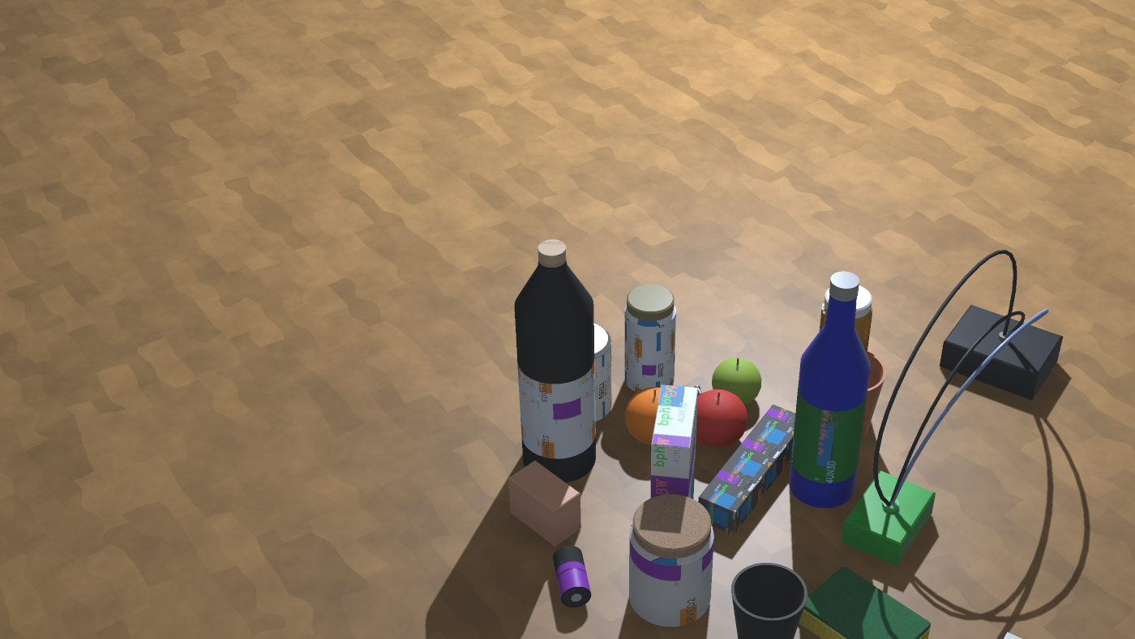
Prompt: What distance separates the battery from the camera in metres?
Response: approx. 1.64 m

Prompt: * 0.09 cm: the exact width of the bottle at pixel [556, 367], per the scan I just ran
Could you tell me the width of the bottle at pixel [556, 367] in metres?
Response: I think there's been a mix-up: it looks like 0.09 m, not 0.09 cm.

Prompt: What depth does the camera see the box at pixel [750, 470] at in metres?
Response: approx. 1.76 m

